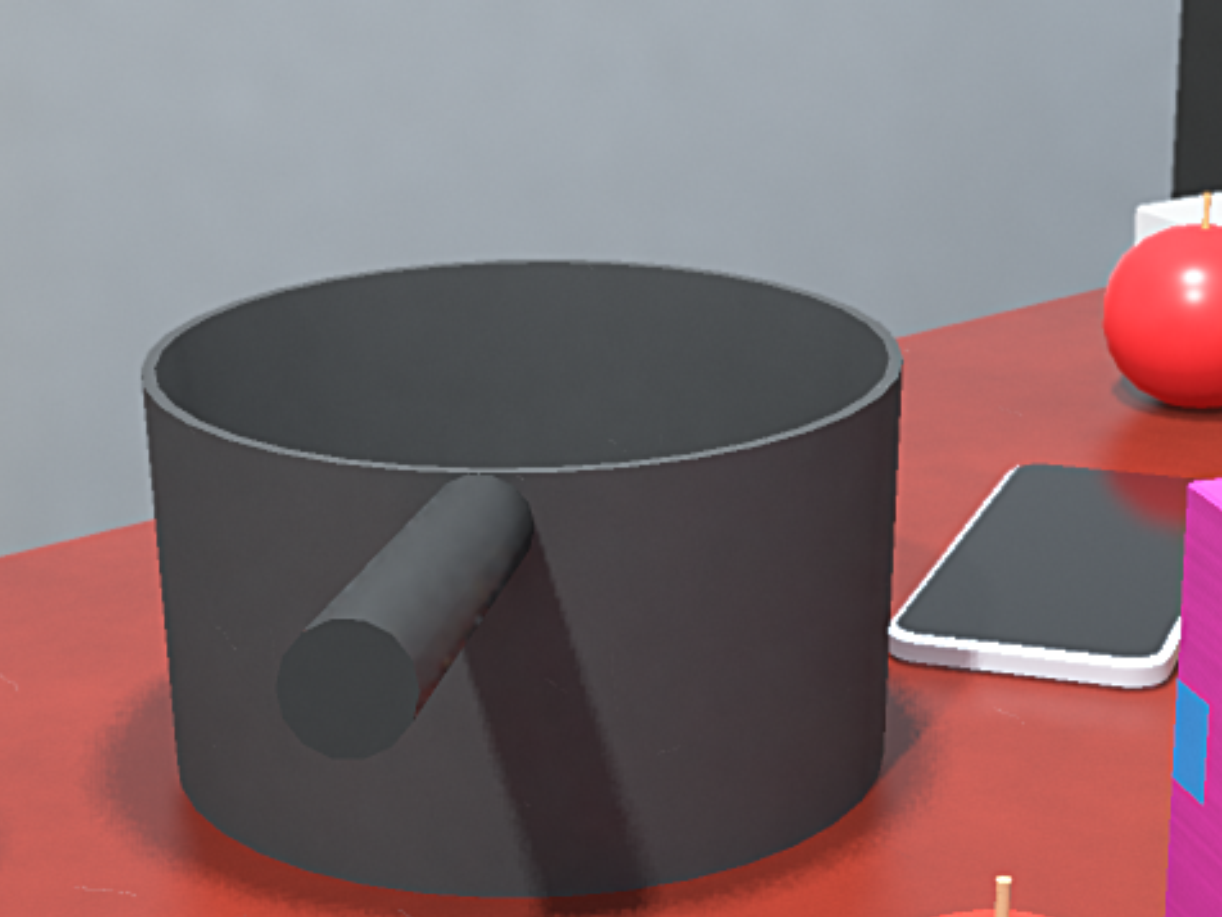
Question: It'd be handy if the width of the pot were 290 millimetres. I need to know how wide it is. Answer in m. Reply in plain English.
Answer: The width of the pot is 0.161 meters.

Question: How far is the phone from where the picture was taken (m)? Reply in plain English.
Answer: The camera is separated from the phone by 0.843 meters.

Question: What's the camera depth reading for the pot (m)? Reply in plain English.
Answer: The scene depth at the pot is 0.669 meters.

